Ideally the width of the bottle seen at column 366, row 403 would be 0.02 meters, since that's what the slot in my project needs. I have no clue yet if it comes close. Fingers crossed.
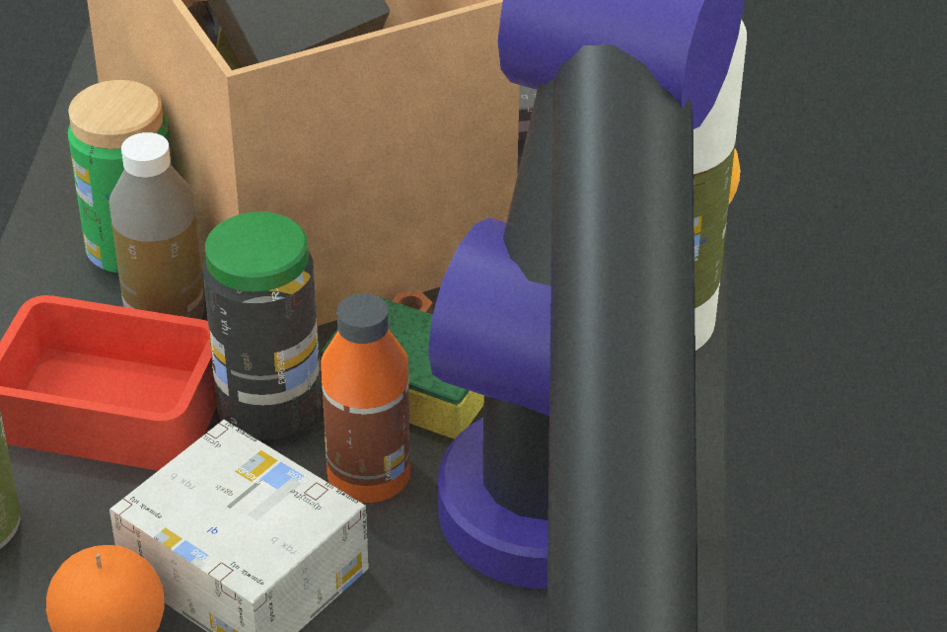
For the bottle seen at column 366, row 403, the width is 0.05 meters.
